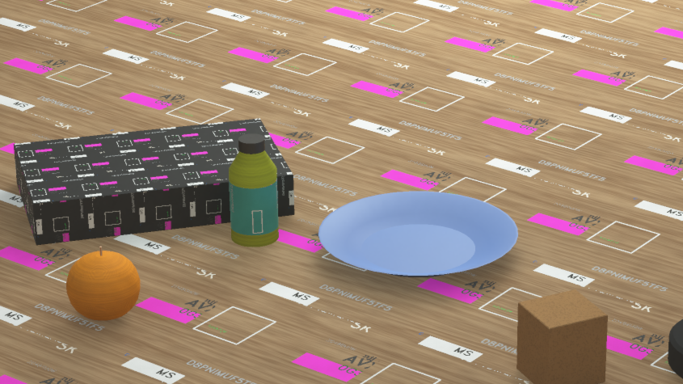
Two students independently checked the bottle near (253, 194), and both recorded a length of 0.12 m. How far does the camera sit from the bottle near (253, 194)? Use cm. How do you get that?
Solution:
True size: about 12.0 cm (from the question)
Endpoints: (251, 133), (255, 246)
Apparent size = sqrt((255 - 251)^2 + (246 - 133)^2) = 113 px
Focal length: about 2210 px
Depth = focal length * true size / apparent size = 2210 * 12.0 / 113 = 234.7 cm
